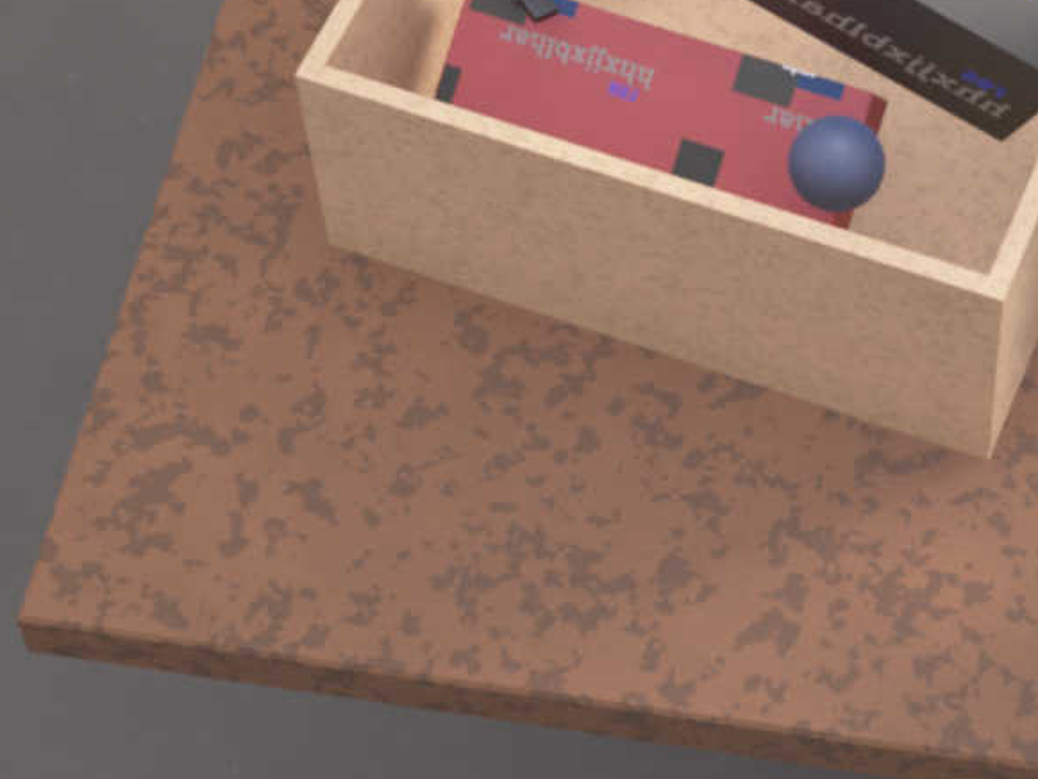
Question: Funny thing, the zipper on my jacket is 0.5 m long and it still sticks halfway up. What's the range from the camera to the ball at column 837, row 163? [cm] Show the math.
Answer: Physical size ~ 3.9 cm
Edge pixels: (788, 163), (885, 163)
Apparent size = 885 - 788 = 97 px
Focal length ~ 3330 px
Distance = focal length * physical size / apparent size = 3330 * 3.9 / 97 = 133.9 cm
